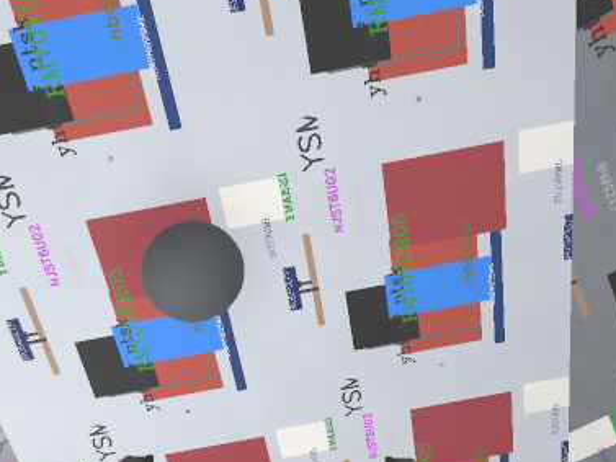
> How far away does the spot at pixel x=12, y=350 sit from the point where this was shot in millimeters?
About 314 millimeters.
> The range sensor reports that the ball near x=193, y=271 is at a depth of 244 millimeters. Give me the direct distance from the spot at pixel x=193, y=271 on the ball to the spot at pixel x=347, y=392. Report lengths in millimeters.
About 153 millimeters.
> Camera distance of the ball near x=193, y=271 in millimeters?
244 millimeters.
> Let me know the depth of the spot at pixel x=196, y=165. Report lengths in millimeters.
About 281 millimeters.
